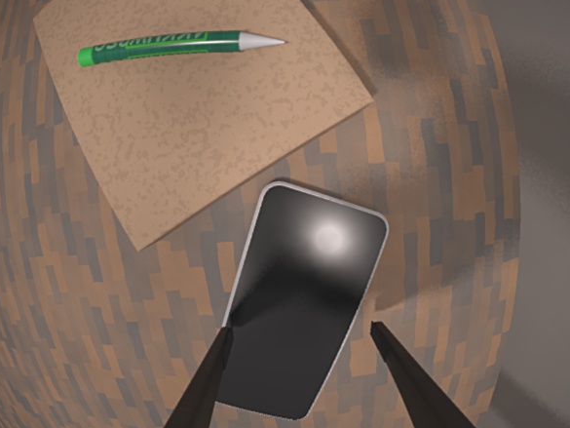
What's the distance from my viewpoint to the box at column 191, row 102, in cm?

Approx. 12.8 cm

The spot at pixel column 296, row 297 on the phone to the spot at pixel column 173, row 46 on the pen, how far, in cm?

Approx. 14.9 cm

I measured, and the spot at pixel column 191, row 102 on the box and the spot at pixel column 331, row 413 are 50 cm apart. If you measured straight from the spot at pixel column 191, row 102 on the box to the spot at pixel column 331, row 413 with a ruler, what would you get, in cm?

50 cm

